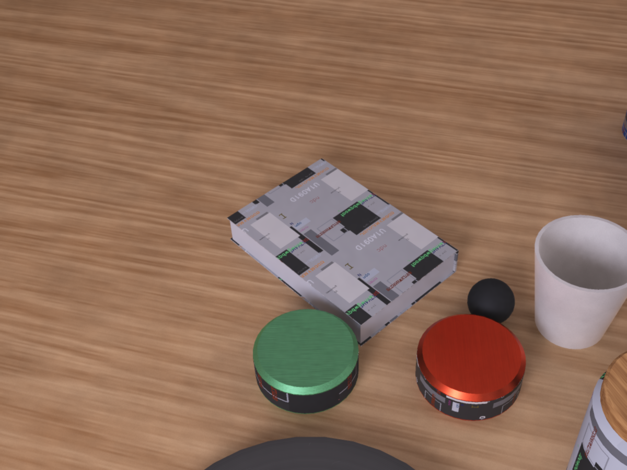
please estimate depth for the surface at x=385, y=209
78.7 cm or so.

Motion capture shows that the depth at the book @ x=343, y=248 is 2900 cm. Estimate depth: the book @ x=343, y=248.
That 2900 cm doesn't fit this picture. I'd estimate 75.4 cm.

